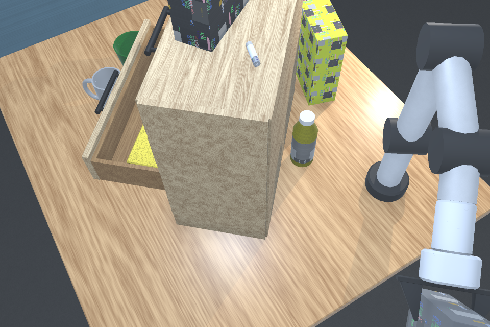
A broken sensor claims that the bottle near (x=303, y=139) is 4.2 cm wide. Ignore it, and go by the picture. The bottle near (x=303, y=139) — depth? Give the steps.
True size ≈ 4.8 cm
Edges: (292, 136), (316, 140)
Size in pixels = √((316 - 292)² + (140 - 136)²) = 24 px
Focal length ≈ 480 px
Depth = focal length · true size / size in pixels = 480 · 4.8 / 24 = 96.0 cm
